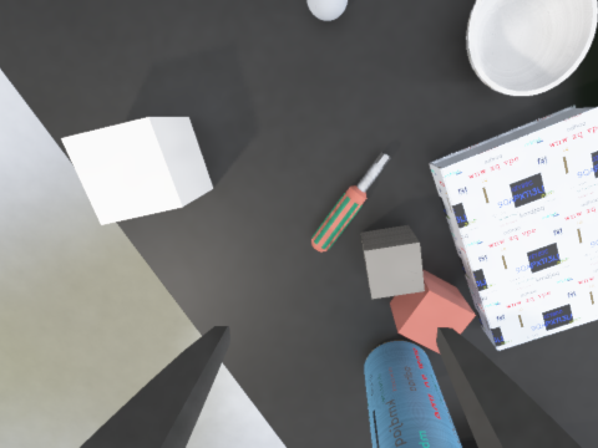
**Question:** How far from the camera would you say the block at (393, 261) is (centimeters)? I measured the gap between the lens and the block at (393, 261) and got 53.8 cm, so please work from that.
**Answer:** 53.8 cm.

